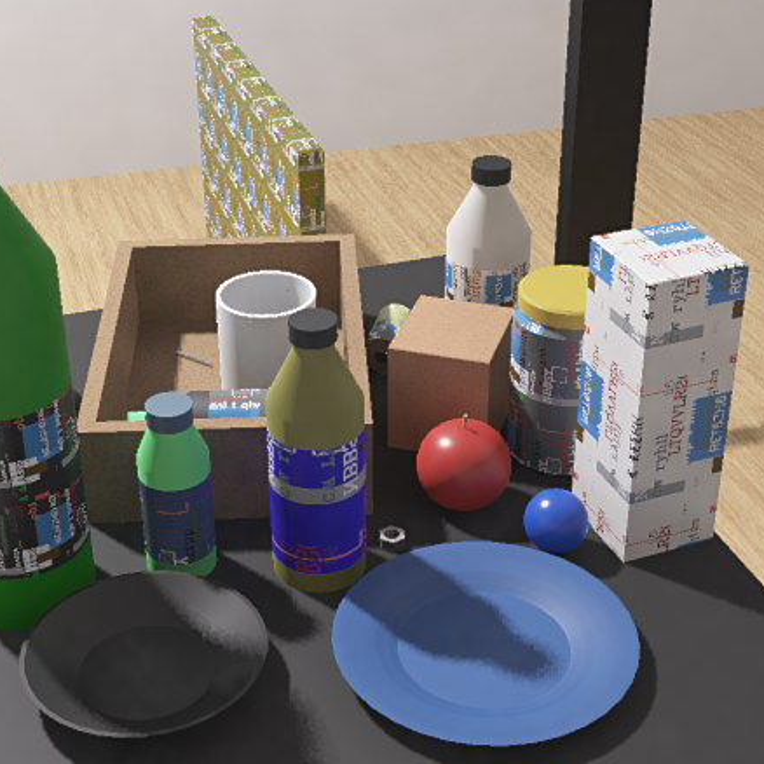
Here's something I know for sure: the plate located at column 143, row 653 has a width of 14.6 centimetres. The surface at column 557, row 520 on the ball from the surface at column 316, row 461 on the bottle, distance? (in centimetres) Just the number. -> 17.2
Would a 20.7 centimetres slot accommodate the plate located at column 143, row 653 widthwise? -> yes
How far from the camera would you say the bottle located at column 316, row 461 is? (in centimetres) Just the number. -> 90.1
